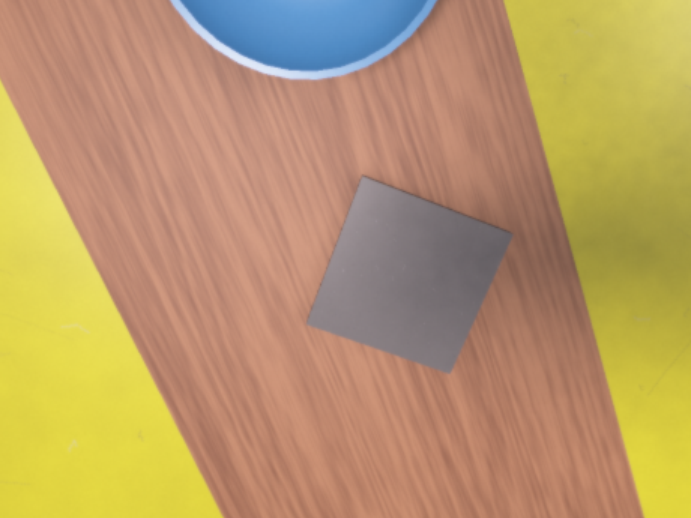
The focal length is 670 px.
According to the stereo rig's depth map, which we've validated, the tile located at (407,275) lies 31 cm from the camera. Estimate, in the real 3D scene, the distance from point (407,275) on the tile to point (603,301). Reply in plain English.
The distance from point (407,275) on the tile to point (603,301) is 9.8 cm.
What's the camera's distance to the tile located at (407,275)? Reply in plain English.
The camera is separated from the tile located at (407,275) by 31 cm.
